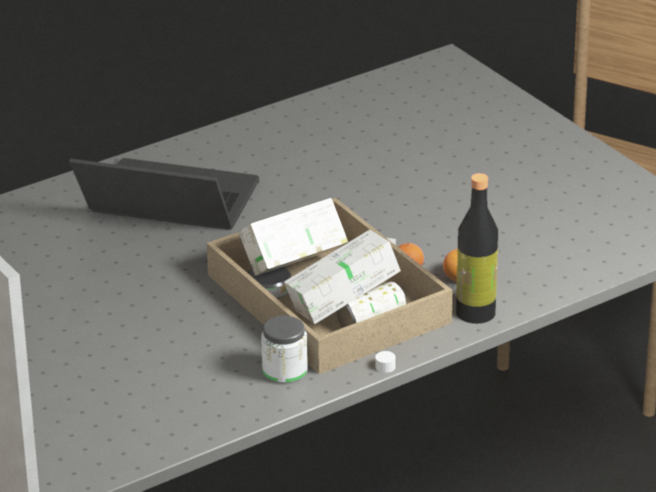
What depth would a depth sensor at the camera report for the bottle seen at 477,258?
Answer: 15 feet
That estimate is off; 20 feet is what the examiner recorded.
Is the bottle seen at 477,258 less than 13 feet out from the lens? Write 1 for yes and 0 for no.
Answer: 0
